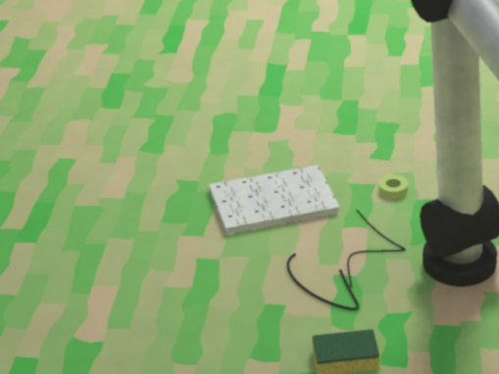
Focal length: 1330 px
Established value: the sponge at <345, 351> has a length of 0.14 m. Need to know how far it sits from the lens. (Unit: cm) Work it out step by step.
Real span ≈ 14.0 cm (given)
Endpoints: (314, 355), (377, 348)
Span in the image = √((377 − 314)² + (355 − 348)²) = 63 px
Depth = focal length × real span ÷ span in the image = 1330 × 14.0 ÷ 63 = 295.6 cm
